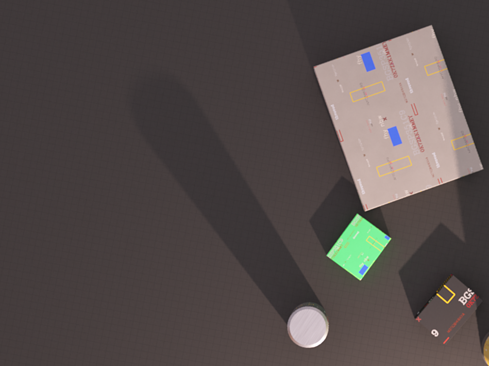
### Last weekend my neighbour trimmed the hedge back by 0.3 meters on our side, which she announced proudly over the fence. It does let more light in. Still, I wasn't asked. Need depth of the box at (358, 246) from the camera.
Approx. 2.4 meters.

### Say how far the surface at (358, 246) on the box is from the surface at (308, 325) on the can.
Approx. 0.2 meters.

